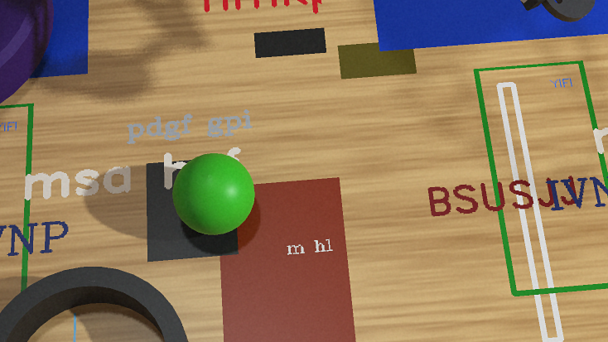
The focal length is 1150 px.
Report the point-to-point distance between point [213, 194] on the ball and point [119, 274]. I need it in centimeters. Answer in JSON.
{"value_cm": 5.7}
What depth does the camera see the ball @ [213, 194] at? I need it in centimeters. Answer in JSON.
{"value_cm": 54.5}
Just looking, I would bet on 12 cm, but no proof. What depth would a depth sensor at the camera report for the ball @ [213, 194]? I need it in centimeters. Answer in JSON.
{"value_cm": 54.5}
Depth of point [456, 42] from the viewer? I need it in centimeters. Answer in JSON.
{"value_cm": 62.2}
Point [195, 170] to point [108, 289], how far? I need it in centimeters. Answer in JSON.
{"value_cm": 6.8}
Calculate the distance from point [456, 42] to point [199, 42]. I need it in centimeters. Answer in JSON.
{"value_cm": 14}
